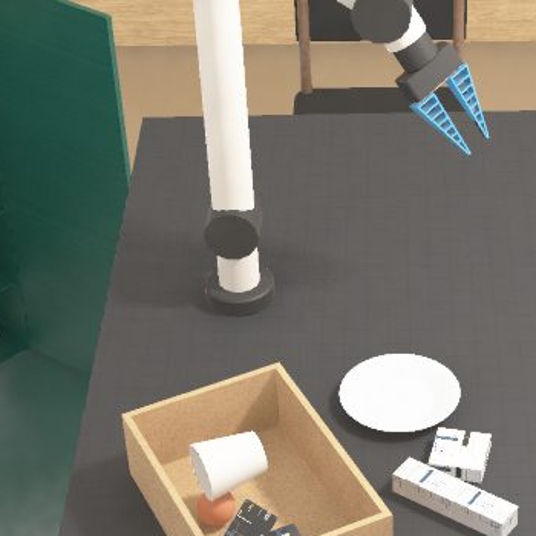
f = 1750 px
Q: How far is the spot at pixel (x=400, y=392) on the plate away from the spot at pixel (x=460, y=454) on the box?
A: approximately 0.2 metres
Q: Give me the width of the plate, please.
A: approximately 0.19 metres
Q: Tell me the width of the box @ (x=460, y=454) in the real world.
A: approximately 0.08 metres
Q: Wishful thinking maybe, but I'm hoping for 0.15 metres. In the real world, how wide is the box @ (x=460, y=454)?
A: approximately 0.08 metres
